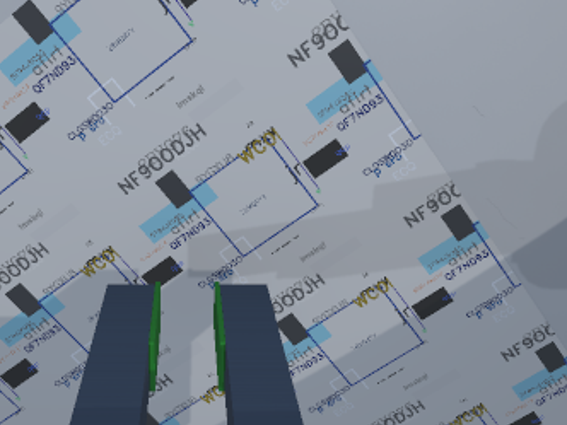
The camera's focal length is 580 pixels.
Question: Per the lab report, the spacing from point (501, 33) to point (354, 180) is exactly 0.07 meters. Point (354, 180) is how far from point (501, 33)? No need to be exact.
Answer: 0.07 meters.

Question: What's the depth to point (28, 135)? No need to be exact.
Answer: 0.2 meters.

